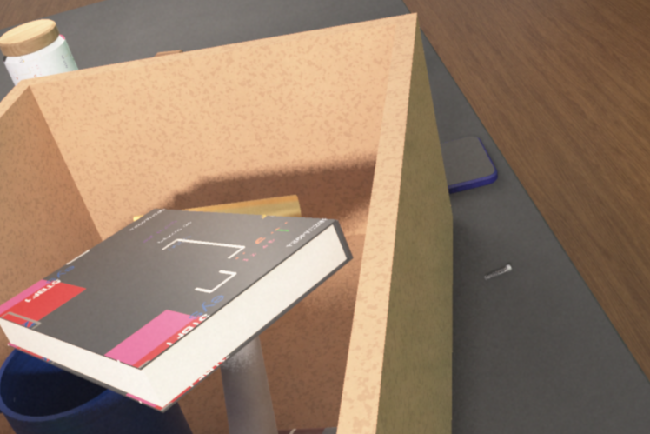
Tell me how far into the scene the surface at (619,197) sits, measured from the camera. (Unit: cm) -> About 166.9 cm
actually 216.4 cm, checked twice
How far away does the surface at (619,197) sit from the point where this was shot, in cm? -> 216.4 cm
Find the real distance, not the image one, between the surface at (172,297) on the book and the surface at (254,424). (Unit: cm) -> About 12.1 cm
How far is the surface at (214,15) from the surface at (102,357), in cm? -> About 112.6 cm
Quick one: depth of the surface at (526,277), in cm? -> About 73.7 cm
